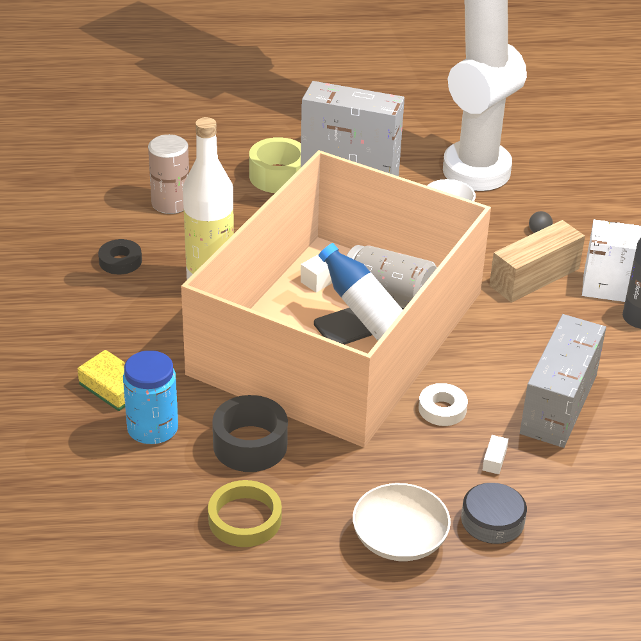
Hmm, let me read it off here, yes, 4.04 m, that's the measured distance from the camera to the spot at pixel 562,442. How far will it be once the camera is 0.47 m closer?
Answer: Going by the figure you gave, it's 3.57 m.
